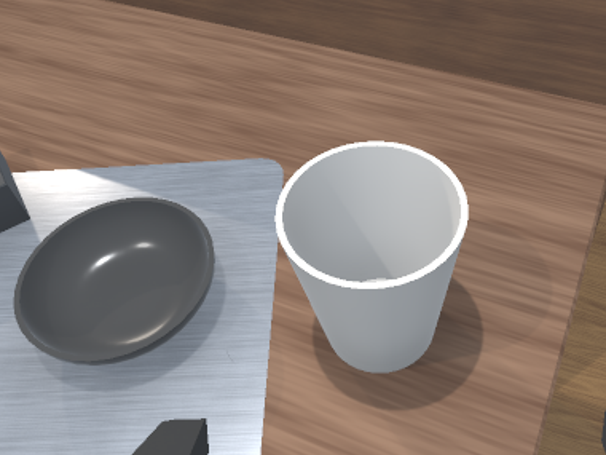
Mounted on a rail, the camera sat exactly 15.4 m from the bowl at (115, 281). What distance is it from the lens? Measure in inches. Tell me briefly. Roughly 15.4 in. The 15.4 m figure must have the wrong number or unit.
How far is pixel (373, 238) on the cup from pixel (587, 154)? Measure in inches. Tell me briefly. Roughly 6.6 in.
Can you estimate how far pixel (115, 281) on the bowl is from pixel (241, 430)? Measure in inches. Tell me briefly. The distance is about 4.7 in.
